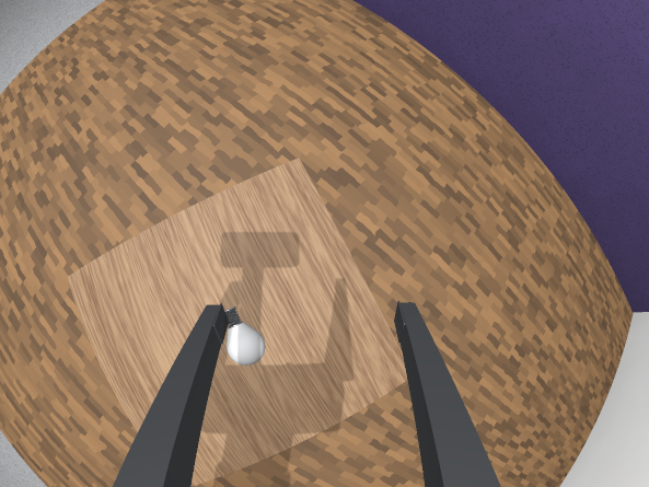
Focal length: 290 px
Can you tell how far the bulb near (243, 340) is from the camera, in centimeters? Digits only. 24.8
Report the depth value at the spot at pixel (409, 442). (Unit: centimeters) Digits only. 28.9
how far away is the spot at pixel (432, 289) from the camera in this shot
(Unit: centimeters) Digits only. 32.8
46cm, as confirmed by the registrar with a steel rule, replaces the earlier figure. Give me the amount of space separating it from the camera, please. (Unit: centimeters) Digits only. 46
